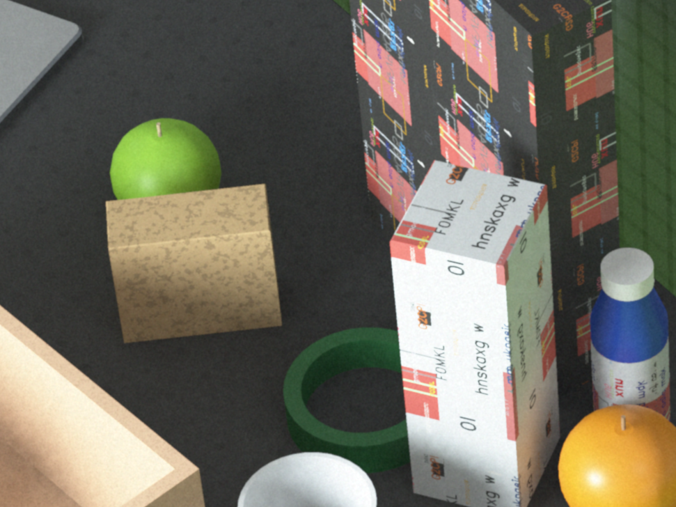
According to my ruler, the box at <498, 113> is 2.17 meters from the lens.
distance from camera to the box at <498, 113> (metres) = 2.17
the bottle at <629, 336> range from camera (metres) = 2.18
